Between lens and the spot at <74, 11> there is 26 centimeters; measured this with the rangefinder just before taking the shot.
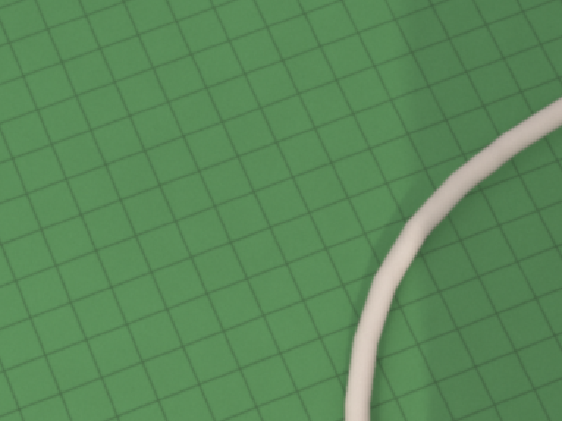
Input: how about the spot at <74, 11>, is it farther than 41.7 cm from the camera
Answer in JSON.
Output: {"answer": false}
